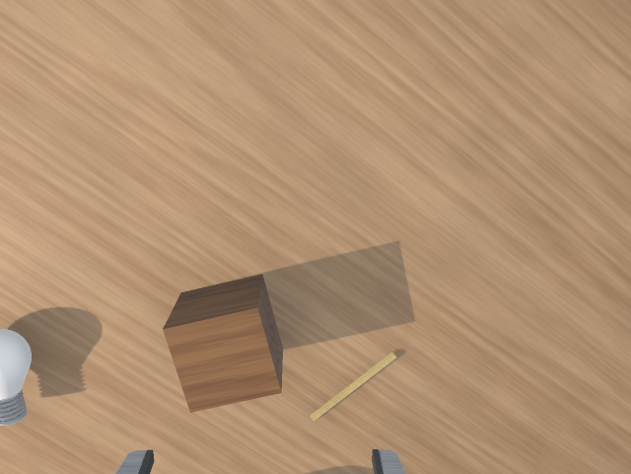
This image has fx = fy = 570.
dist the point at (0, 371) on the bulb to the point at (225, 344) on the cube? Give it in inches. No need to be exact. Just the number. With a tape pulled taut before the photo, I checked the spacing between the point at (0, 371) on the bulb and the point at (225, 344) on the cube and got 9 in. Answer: 9
